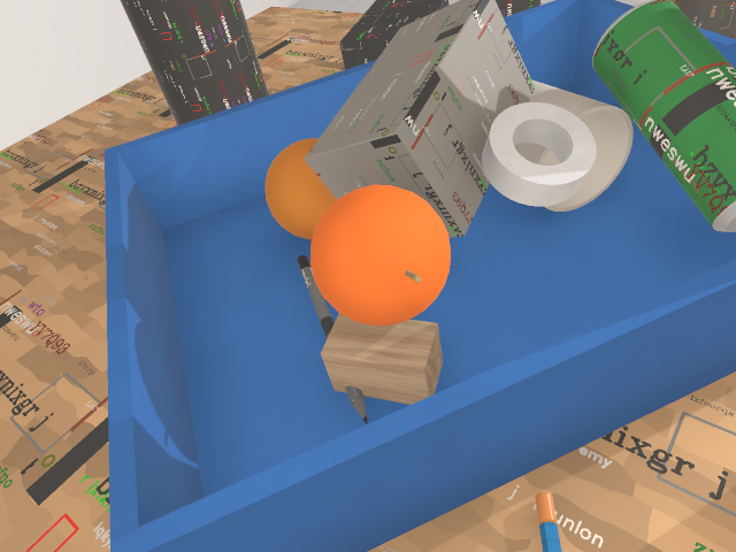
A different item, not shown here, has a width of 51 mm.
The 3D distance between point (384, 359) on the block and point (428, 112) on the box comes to 124 mm.
